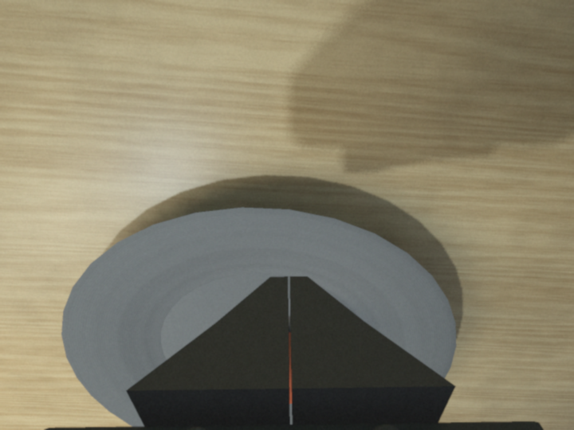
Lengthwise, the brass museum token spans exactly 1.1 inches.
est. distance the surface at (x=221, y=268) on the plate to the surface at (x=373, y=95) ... 4.7 inches
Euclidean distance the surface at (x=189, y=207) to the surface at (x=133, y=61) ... 2.7 inches
